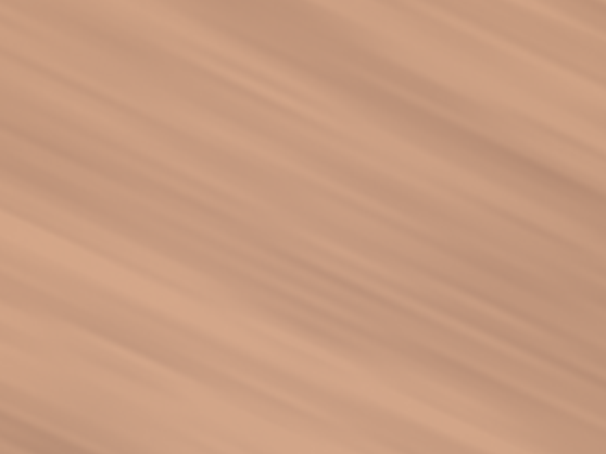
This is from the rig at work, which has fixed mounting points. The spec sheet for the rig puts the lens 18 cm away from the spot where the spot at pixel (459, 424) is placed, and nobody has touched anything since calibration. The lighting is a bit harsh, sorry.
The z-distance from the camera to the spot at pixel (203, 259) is 16.9 cm.
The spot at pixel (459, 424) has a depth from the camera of 18 cm.
